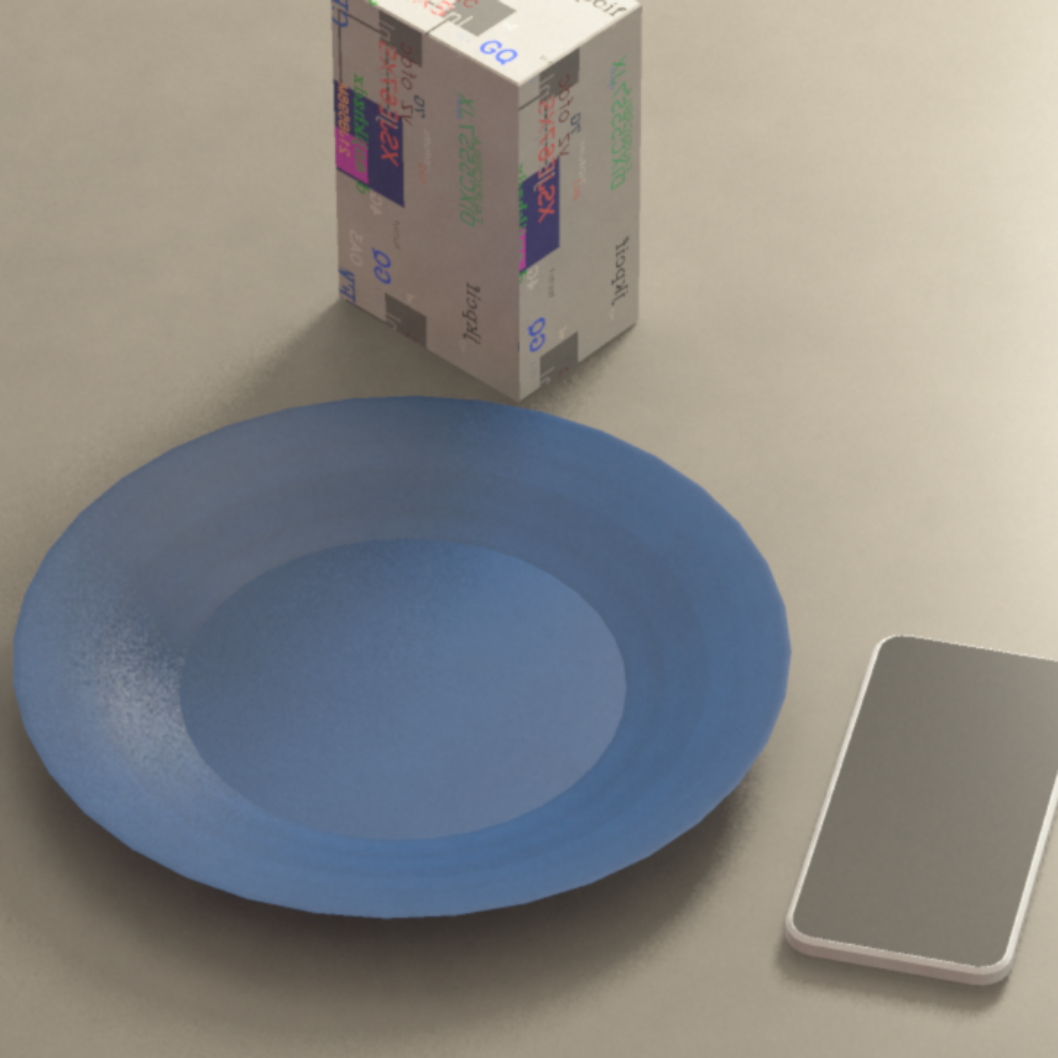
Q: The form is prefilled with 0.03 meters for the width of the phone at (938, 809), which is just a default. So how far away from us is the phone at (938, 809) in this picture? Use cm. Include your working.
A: Actual span: about 7.6 cm
Edges: (832, 778), (1046, 839)
Span in pixels = sqrt((1046 - 832)^2 + (839 - 778)^2) = 223 px
Focal length: about 6630 px
Depth = focal length * actual span / span in pixels = 6630 * 7.6 / 223 = 226.0 cm
